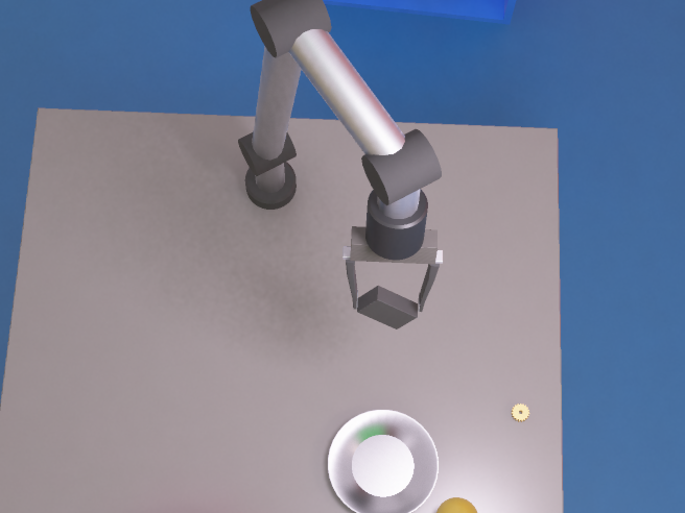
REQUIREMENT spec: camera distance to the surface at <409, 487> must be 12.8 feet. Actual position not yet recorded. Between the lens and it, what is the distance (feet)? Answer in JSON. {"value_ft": 6.9}
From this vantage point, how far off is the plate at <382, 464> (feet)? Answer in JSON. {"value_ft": 6.9}
